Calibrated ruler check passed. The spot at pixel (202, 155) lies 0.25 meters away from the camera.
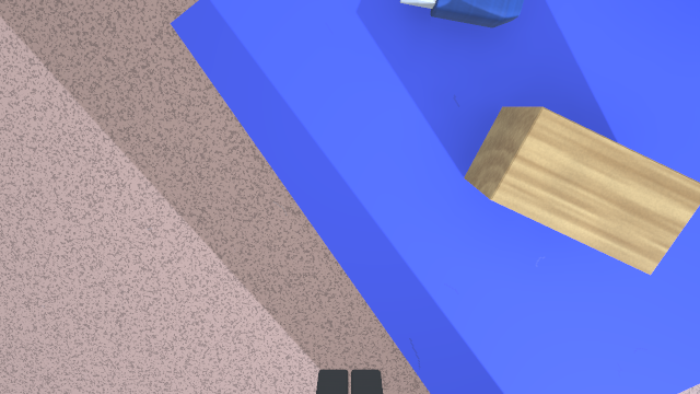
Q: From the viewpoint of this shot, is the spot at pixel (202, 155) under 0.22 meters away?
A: No
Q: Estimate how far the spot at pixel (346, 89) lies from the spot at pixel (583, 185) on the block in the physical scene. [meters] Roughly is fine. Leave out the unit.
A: 0.13
